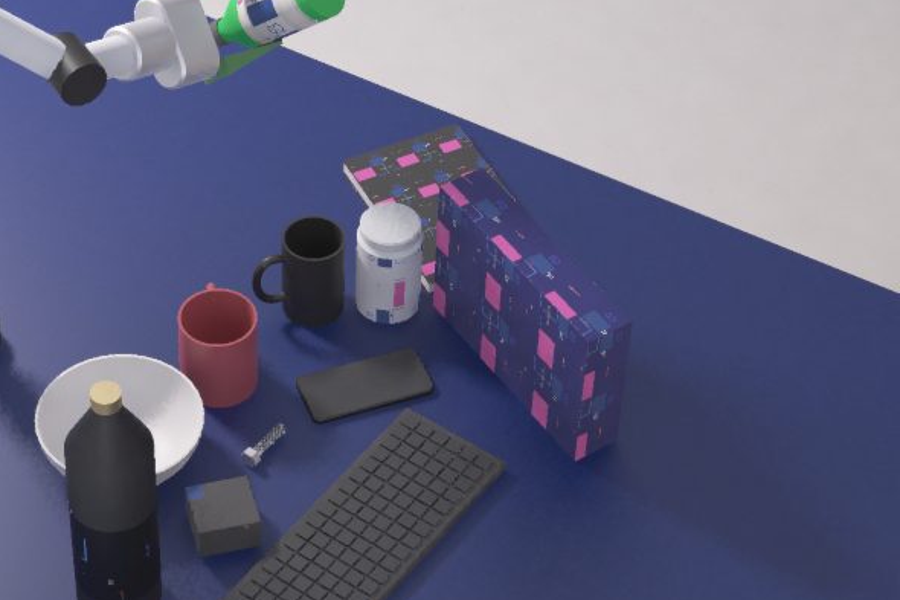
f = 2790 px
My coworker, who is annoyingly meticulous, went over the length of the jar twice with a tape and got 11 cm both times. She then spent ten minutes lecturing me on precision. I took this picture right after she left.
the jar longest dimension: 11 cm.
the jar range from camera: 243 cm.
